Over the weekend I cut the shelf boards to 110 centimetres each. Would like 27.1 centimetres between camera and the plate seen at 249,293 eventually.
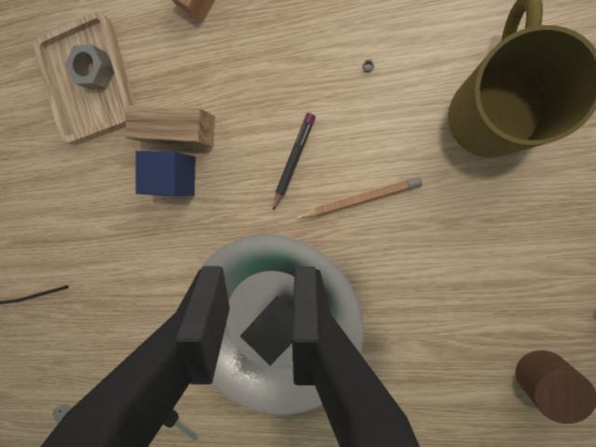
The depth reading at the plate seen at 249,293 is 36.6 centimetres.
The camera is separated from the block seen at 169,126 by 33.5 centimetres.
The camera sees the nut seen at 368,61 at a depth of 32.5 centimetres.
